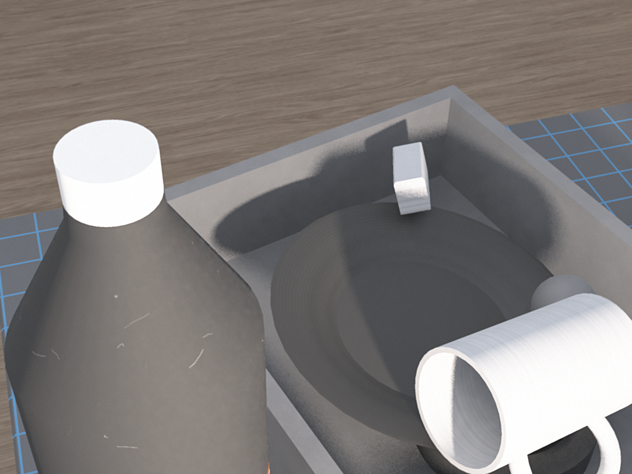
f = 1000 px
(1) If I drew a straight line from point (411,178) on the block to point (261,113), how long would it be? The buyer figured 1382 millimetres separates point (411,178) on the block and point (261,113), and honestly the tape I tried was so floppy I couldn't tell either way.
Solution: roughly 1709 millimetres
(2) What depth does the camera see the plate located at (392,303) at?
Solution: Roughly 612 millimetres from the viewpoint.
